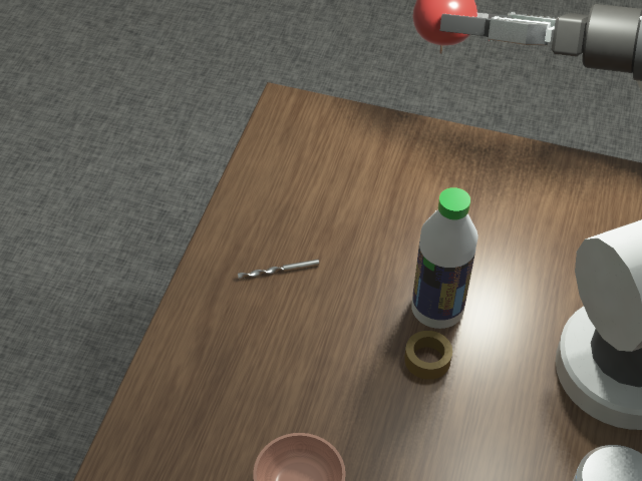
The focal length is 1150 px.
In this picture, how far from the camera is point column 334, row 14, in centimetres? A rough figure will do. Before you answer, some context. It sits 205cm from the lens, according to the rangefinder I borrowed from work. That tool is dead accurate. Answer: 205cm
